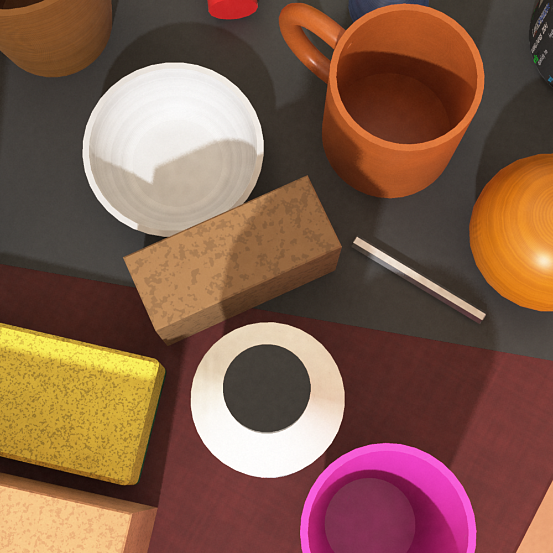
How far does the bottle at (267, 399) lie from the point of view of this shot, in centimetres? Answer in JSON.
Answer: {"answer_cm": 37.9}
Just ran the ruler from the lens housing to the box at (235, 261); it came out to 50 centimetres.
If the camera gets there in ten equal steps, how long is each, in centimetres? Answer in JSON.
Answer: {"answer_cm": 5}
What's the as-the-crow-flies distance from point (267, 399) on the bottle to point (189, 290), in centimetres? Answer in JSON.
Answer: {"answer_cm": 12.5}
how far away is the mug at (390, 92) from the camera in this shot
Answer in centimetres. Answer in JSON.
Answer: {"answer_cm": 57.1}
